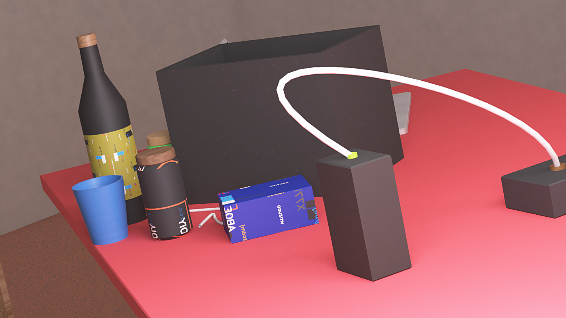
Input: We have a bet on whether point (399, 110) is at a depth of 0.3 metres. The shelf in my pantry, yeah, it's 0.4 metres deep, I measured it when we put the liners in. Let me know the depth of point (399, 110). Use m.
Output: 2.8 metres.
